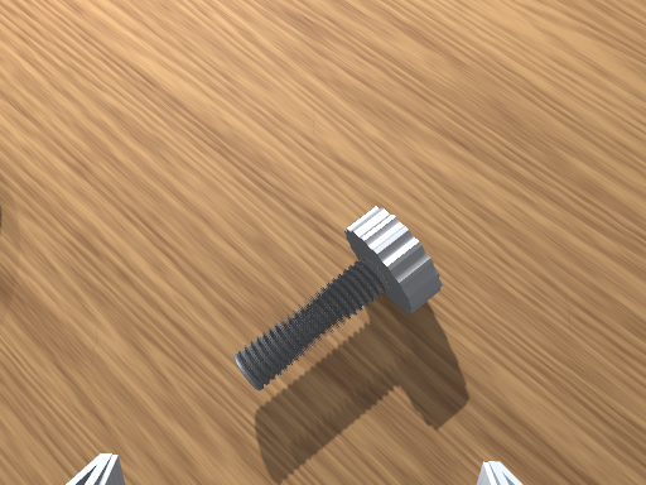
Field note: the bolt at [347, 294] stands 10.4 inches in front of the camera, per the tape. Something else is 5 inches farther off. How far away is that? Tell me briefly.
That would be 15.4 inches.
